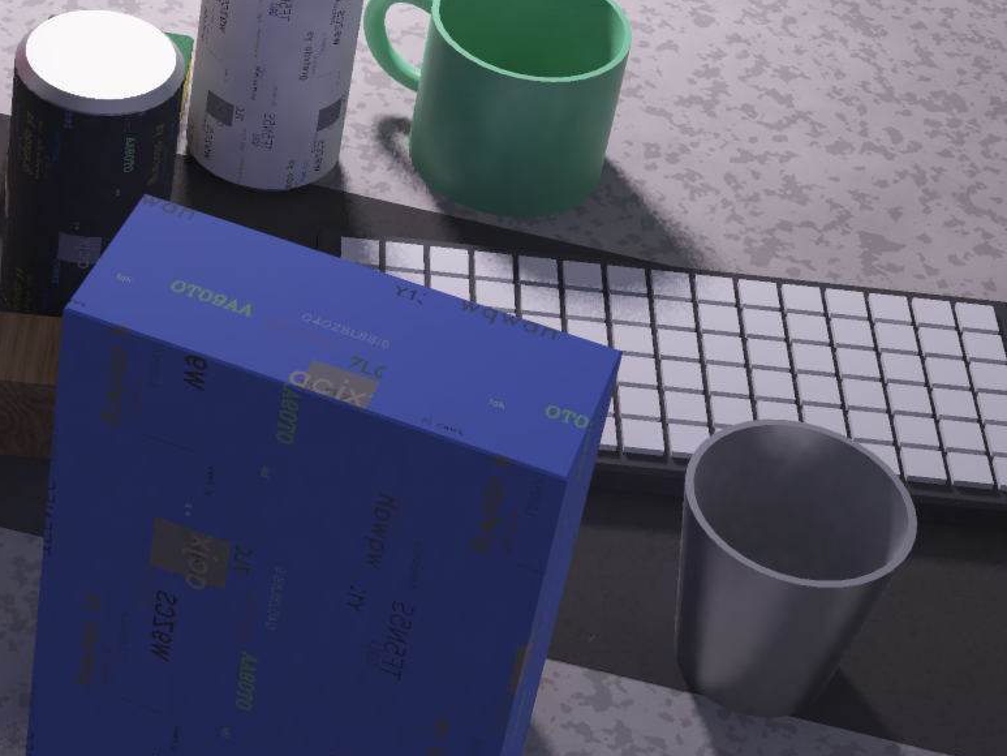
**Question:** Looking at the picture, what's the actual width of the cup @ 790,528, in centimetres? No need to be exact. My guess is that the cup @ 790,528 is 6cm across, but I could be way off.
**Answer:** 8

